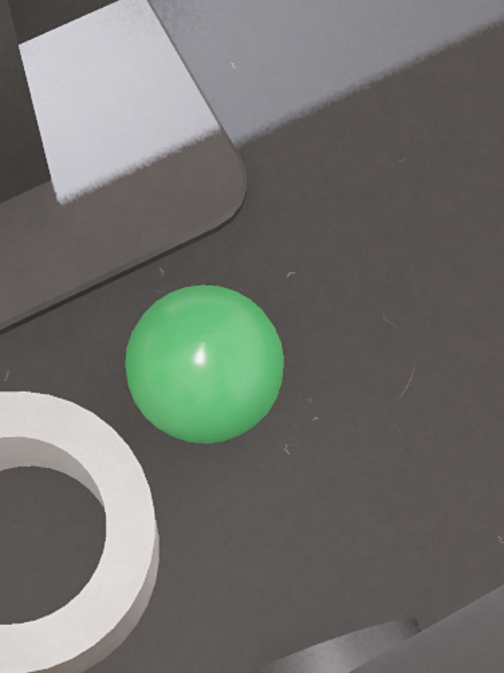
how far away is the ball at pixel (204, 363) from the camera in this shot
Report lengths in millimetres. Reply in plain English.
The distance between the lens and the ball at pixel (204, 363) is 570 millimeters.
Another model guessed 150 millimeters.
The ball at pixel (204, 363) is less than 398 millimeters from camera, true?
no
